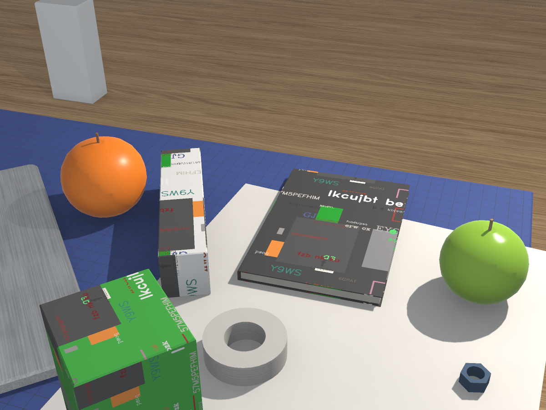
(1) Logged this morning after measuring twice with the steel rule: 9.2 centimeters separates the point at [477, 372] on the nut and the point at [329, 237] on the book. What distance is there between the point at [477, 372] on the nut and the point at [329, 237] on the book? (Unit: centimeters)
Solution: 9.2 centimeters
